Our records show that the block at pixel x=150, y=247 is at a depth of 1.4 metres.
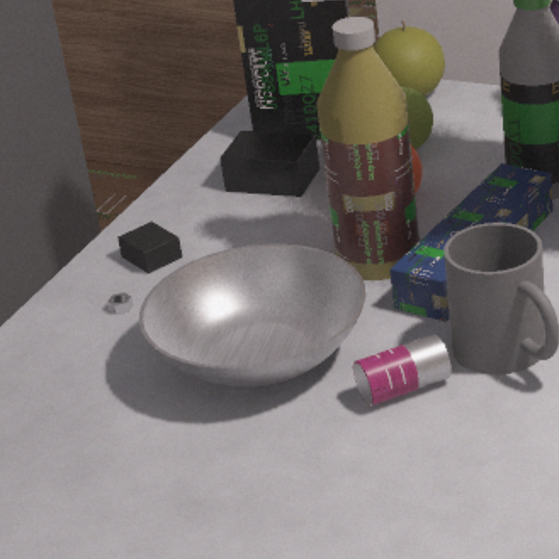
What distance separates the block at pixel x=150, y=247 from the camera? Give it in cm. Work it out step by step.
Distance from the camera = 140.0 cm (as stated)
So the depth is 140.0 cm.
